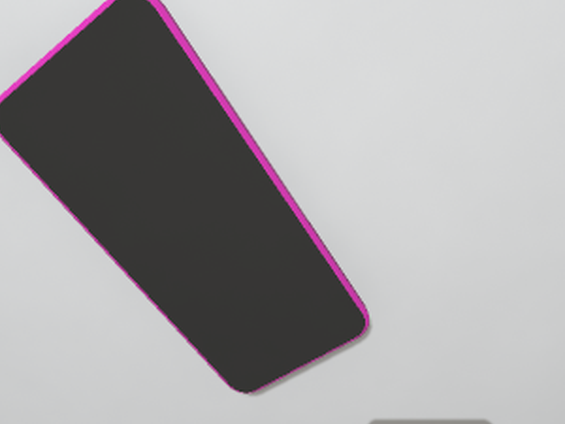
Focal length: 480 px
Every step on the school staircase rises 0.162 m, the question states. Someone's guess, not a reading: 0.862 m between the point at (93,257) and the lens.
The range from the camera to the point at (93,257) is 0.21 m.
